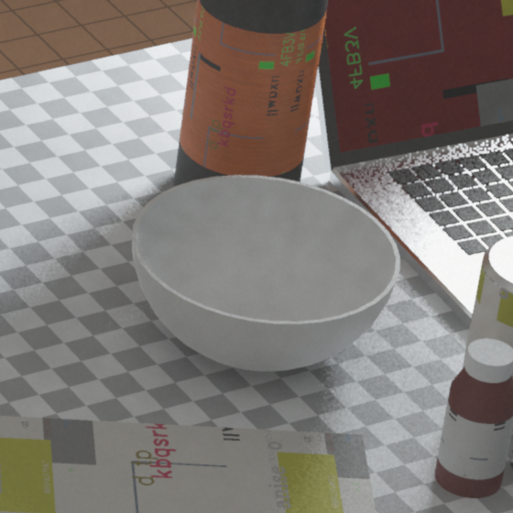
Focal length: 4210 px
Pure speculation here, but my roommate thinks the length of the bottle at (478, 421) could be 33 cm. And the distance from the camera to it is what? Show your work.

Physical size ≈ 10.6 cm
Opposite edges: (465, 497), (493, 339)
Apparent size = √((493 − 465)² + (497 − 339)²) = 160 px
Distance = focal length × physical size / apparent size = 4210 × 10.6 / 160 = 278.9 cm
